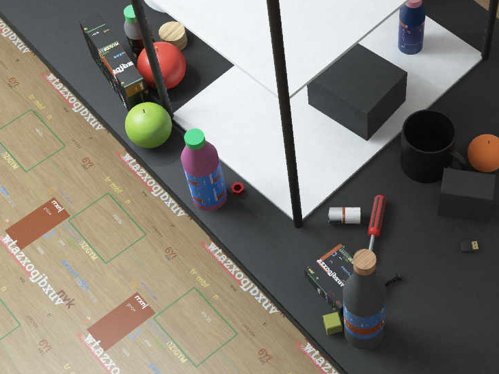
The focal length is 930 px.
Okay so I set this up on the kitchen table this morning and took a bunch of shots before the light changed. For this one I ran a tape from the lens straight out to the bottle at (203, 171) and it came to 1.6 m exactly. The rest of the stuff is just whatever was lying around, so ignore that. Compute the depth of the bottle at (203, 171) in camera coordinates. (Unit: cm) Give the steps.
Distance from the camera ~ 160.0 cm (given)
No estimate is needed, so the answer is 160.0 cm.
